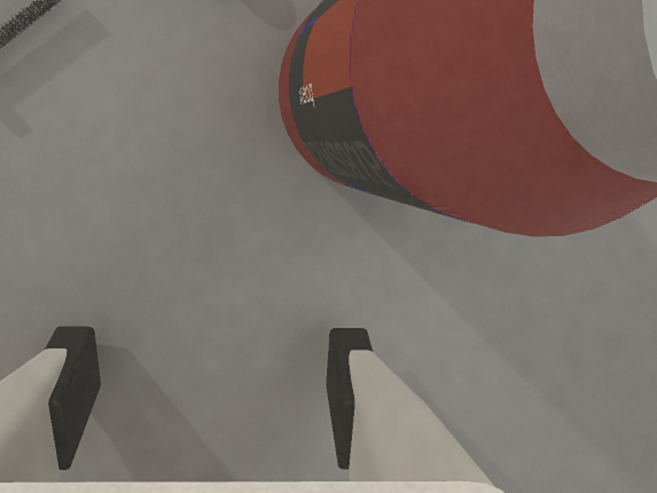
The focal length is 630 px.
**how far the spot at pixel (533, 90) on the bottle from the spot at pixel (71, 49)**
10.7 centimeters.

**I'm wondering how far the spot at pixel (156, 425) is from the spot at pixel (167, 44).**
8.9 centimeters.

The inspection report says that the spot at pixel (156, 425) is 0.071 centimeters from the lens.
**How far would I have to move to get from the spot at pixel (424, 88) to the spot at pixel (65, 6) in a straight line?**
9.6 centimeters.

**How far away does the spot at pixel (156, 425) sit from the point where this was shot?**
About 14.9 centimeters, going by the photo. Is 0.071 centimeters a typo?

